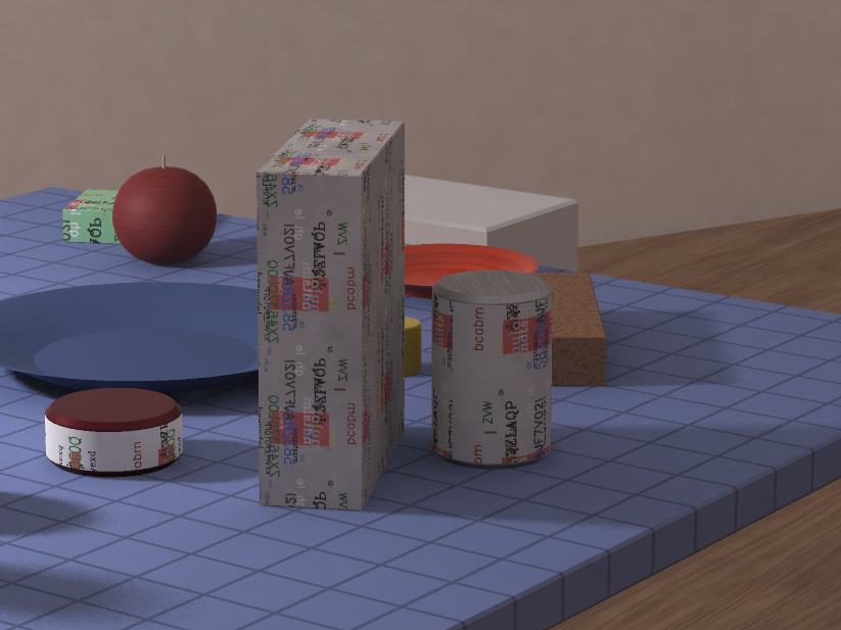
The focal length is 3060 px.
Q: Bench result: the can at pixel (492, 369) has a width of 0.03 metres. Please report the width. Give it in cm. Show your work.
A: Actual span = 3.0 cm, as given
Answer: 3.0 cm
